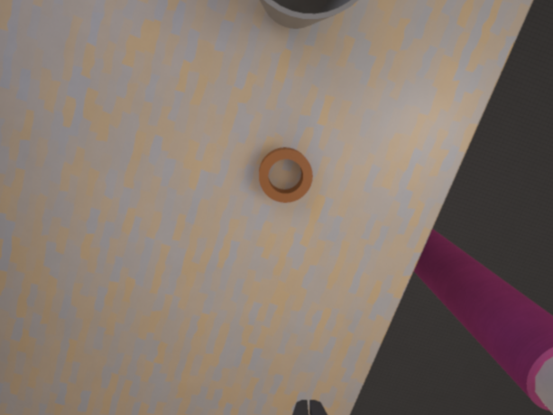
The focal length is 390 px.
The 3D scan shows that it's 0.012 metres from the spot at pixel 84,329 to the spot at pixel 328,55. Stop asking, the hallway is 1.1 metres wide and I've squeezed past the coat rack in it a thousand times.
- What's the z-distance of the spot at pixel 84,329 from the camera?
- 0.408 metres
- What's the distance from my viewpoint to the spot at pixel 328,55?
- 0.348 metres
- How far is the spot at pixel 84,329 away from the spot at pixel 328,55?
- I think there's been a mix-up: it looks like 0.367 metres, not 0.012 metres.
